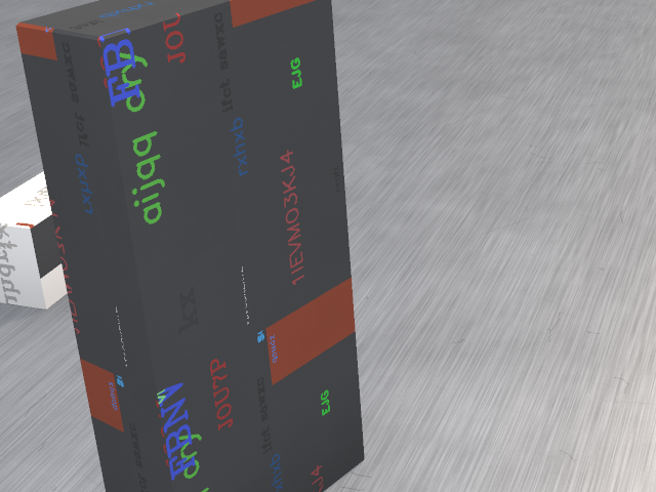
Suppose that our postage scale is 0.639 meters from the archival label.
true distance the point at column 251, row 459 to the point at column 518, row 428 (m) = 0.112
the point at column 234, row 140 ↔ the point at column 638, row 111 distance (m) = 0.468
